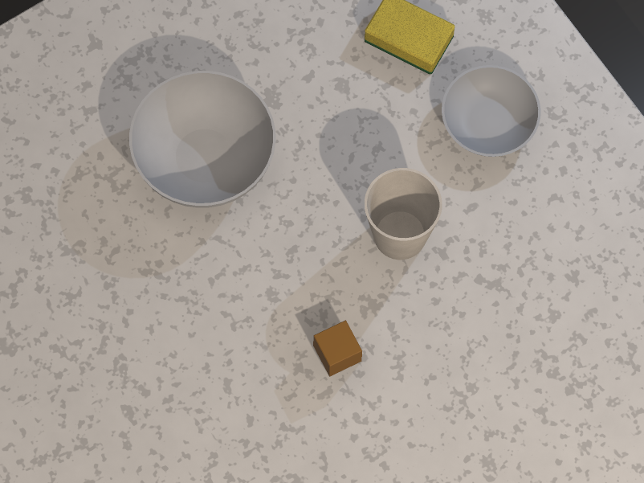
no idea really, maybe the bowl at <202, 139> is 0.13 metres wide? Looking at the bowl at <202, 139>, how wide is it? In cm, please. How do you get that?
Distance from the camera ≈ 277.9 cm
Endpoints: (129, 139), (275, 139)
Size in pixels = 275 - 129 = 146 px
Focal length ≈ 2460 px
Real size = distance from the camera × size in pixels / focal length = 277.9 × 146 / 2460 = 16.5 cm
